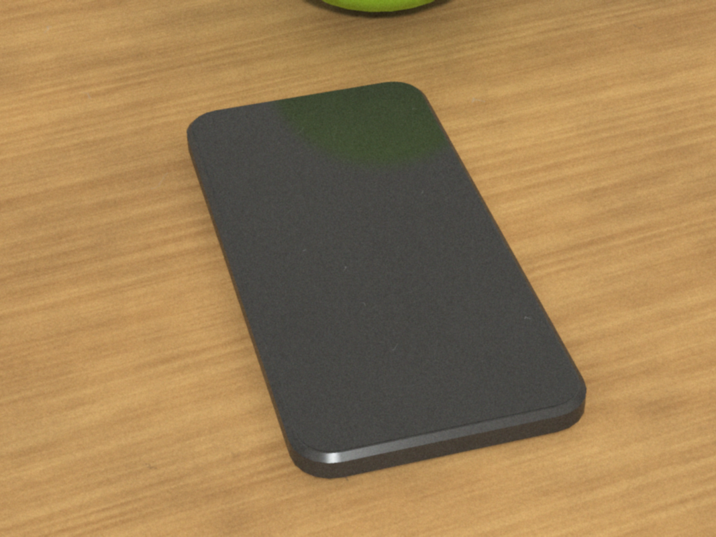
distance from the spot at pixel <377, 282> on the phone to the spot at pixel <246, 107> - 9 cm.
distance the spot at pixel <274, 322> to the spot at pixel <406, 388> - 4 cm.
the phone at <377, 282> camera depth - 41 cm.
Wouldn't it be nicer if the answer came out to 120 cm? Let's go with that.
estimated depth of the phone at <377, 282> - 41 cm.
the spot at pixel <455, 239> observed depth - 43 cm.
